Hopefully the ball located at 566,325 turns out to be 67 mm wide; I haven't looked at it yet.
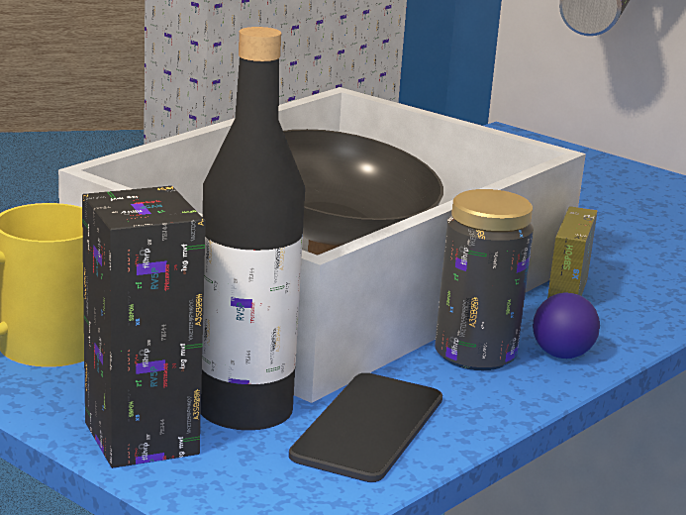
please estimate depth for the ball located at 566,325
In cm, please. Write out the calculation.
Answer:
True size ~ 5.5 cm
Opposite edges: (533, 325), (599, 325)
Size in the image = 599 - 533 = 66 px
Focal length ~ 1480 px
Depth = focal length * true size / size in the image = 1480 * 5.5 / 66 = 123.3 cm
